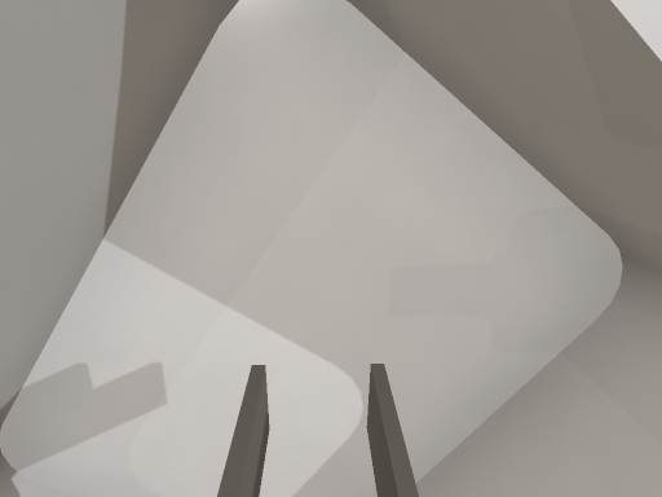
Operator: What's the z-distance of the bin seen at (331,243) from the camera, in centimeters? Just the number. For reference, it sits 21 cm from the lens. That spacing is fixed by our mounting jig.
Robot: 21
